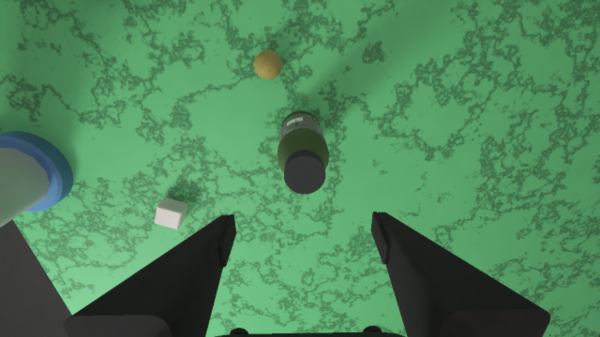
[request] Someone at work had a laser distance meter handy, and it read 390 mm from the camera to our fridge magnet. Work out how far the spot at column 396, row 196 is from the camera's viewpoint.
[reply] 349 mm.
